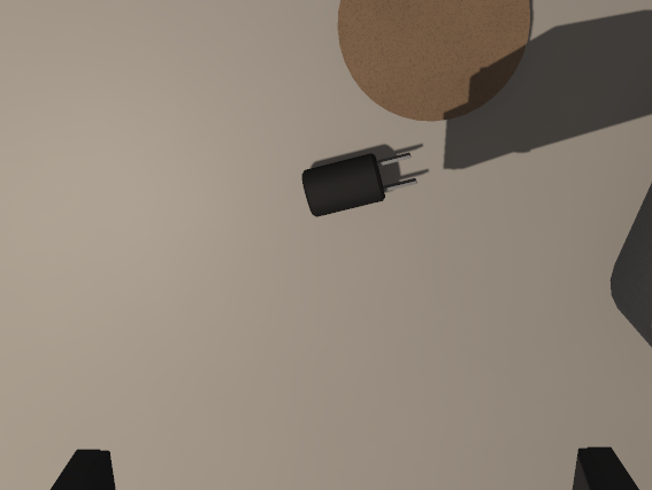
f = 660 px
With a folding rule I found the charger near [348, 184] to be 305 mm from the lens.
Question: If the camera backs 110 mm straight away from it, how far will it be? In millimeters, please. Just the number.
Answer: 415

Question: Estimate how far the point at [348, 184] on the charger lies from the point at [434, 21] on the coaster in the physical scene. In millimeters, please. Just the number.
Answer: 83

